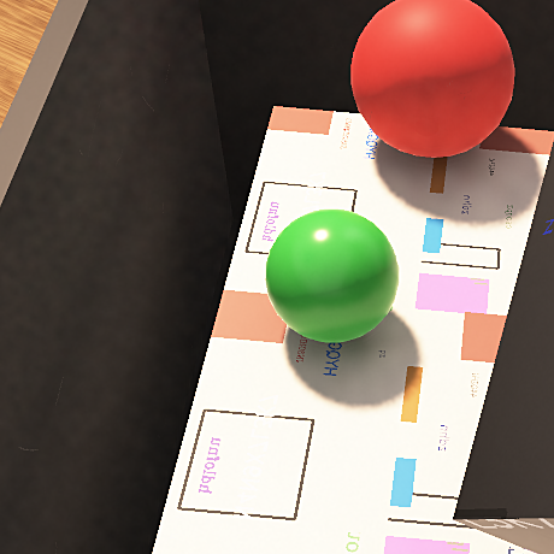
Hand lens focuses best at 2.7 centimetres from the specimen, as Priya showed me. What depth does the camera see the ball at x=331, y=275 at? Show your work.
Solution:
Physical size ≈ 4.1 cm
Edges: (265, 275), (398, 275)
Size in the image = 398 - 265 = 133 px
Focal length ≈ 1250 px
Depth = focal length * physical size / size in the image = 1250 * 4.1 / 133 = 38.5 cm
